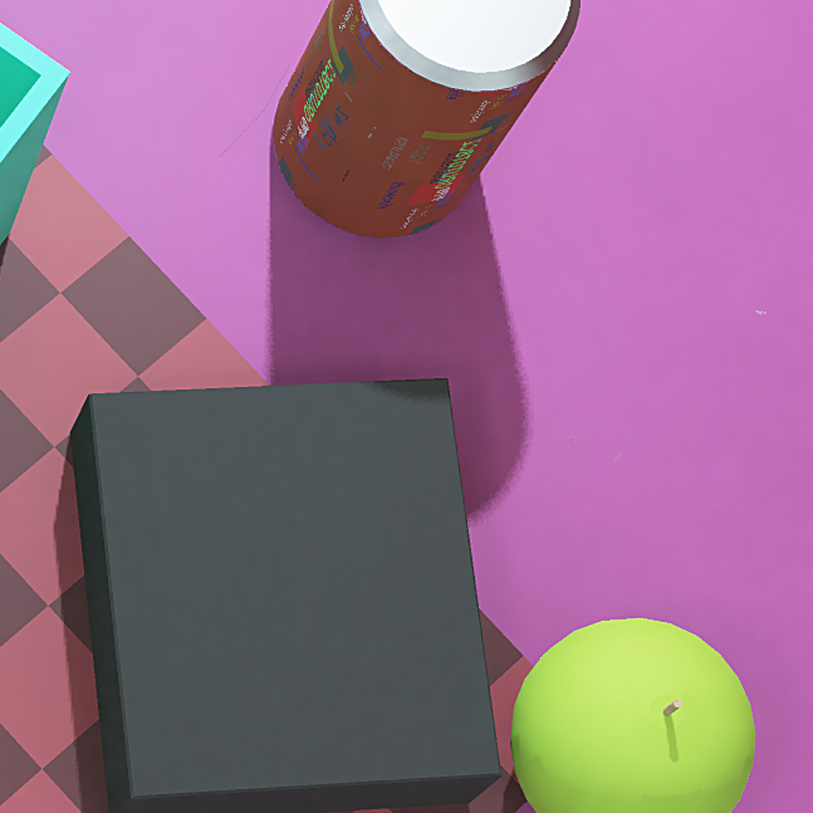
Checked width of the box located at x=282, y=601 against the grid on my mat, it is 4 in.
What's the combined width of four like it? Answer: 16 in.
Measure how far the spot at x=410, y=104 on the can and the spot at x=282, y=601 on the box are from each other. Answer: 5 in.
